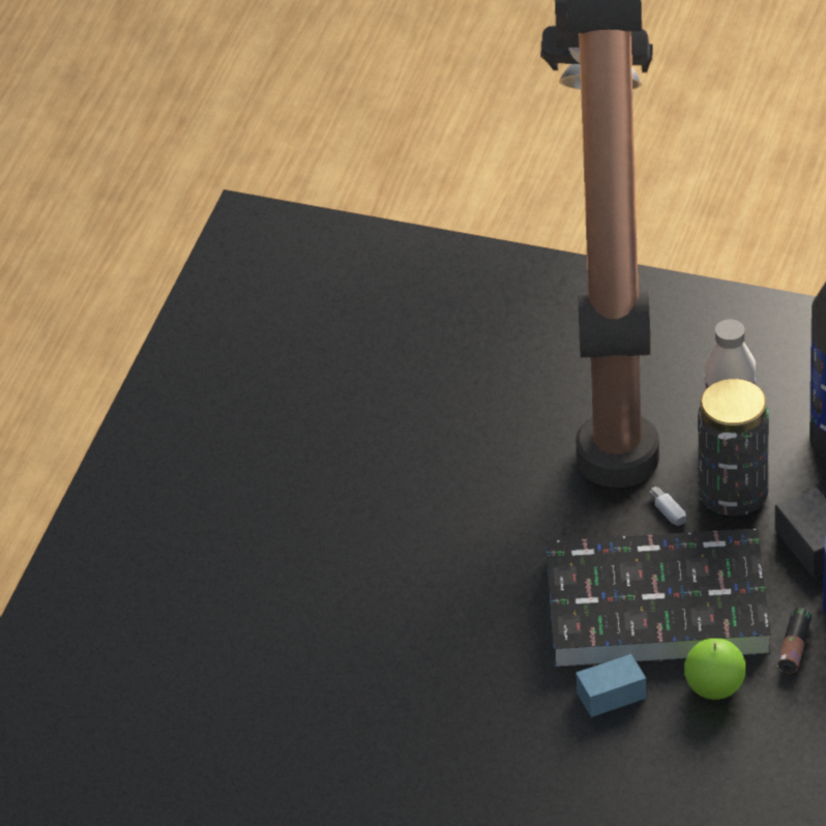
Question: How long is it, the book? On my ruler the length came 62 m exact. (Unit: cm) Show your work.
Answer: 62 m can't be right, so I'll go by the picture.
Depth ≈ 441.2 cm
Edges: (550, 604), (765, 591)
Size in the image = √((765 - 550)² + (604 - 591)²) = 215 px
Focal length ≈ 4430 px
True size = depth × size in the image / focal length = 441.2 × 215 / 4430 = 21.4 cm
